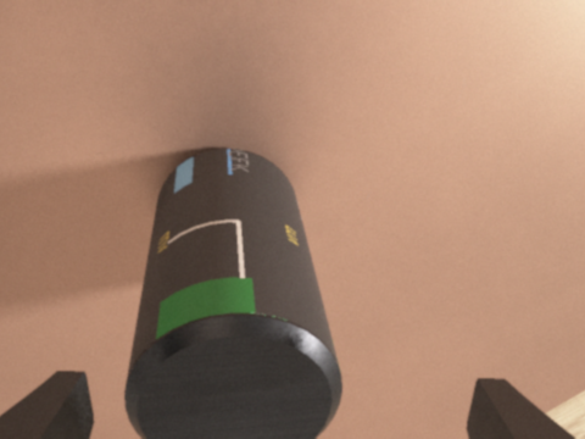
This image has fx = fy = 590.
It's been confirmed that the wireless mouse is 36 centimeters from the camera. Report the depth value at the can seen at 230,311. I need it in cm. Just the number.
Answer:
16
